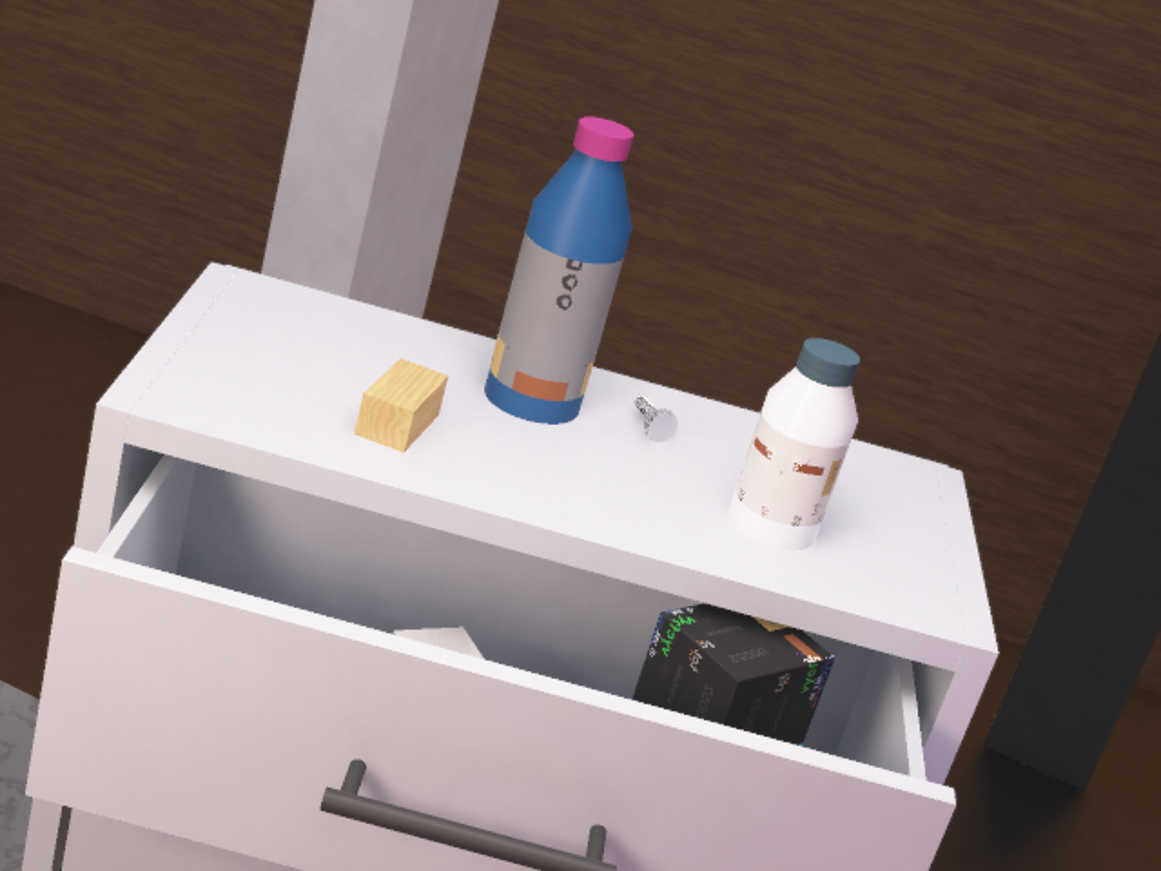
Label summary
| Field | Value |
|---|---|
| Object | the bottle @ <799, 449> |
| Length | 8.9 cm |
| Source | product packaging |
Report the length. 8.9 cm
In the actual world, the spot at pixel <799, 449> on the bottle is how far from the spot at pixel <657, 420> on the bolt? 9.4 cm
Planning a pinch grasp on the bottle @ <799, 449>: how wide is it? 3.9 cm
